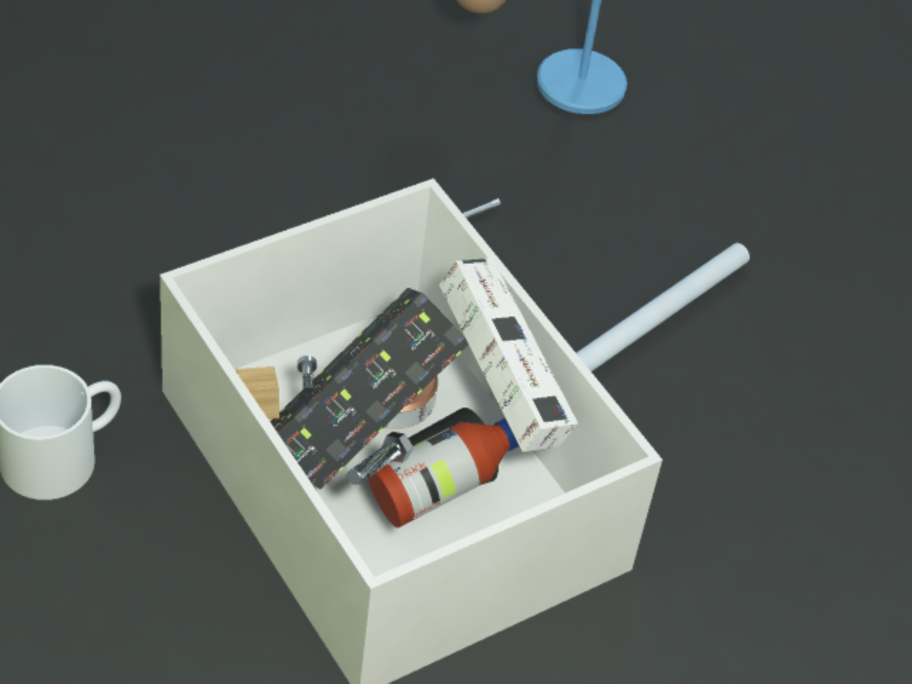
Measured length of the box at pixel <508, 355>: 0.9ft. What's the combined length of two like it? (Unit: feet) 1.8ft
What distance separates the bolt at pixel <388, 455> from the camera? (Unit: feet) approximately 8.2ft
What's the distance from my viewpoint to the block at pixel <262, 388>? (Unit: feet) approximately 8.6ft
